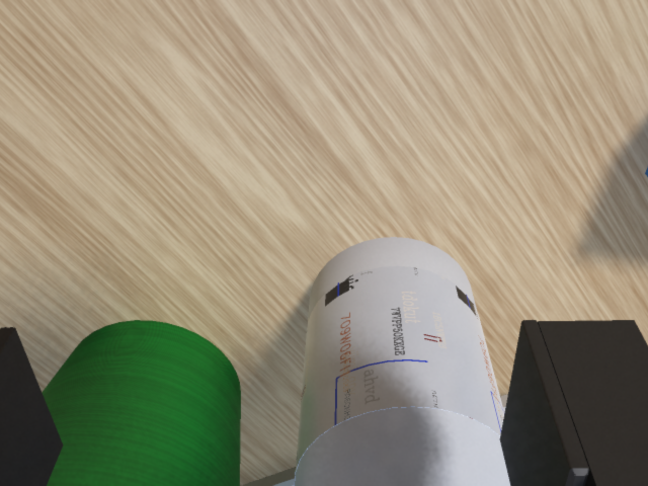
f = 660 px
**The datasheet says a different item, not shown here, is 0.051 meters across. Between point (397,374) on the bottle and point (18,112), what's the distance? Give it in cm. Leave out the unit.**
11.8

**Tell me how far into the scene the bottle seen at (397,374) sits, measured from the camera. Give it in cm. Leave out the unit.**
14.5

